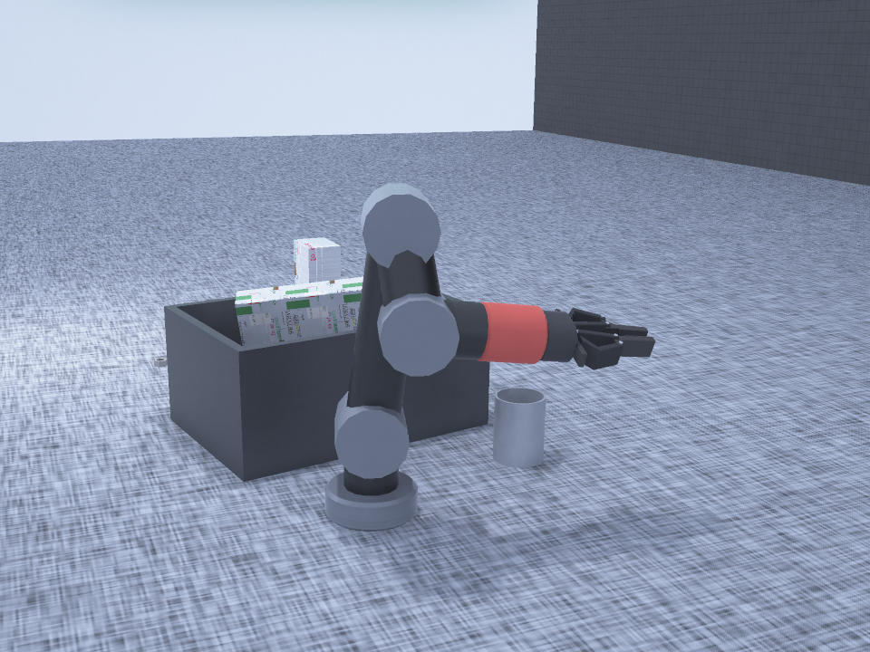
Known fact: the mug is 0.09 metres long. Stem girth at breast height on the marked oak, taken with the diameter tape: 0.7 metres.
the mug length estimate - 0.09 metres.
